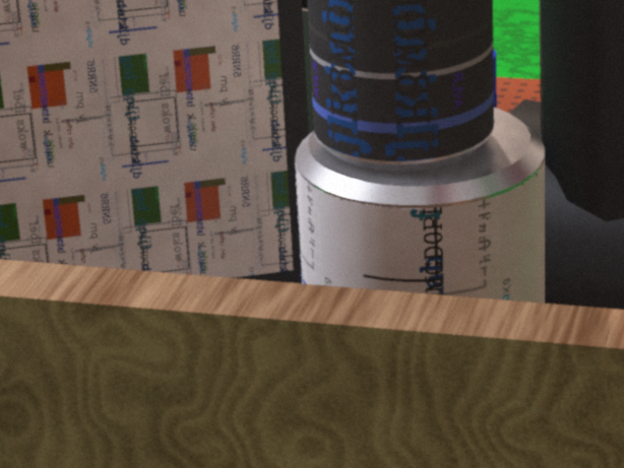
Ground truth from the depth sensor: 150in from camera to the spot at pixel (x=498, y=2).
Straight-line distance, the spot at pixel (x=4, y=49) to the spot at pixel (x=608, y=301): 9.8in.
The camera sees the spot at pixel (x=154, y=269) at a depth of 32.4in.
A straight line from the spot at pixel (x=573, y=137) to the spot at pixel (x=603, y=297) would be 2.5in long.
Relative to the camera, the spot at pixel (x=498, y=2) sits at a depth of 150in.
